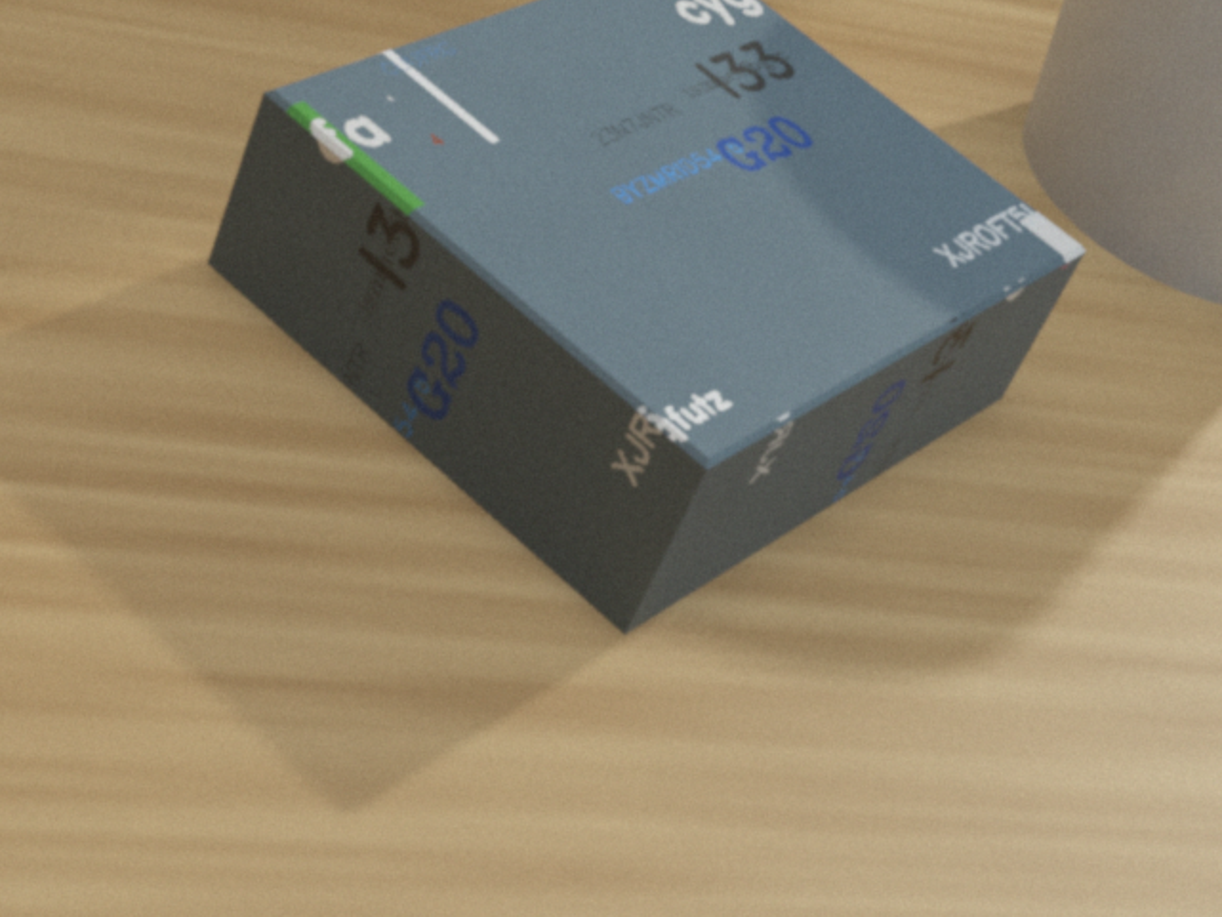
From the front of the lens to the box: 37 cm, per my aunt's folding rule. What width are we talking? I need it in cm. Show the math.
Distance from the camera = 37.0 cm (your figure)
Edge pixels: (408, 45), (886, 470)
Apparent span = √((886 - 408)² + (470 - 45)²) = 640 px
Focal length ≈ 2790 px
Physical span = distance from the camera × apparent span / focal length = 37.0 × 640 / 2790 = 8.5 cm
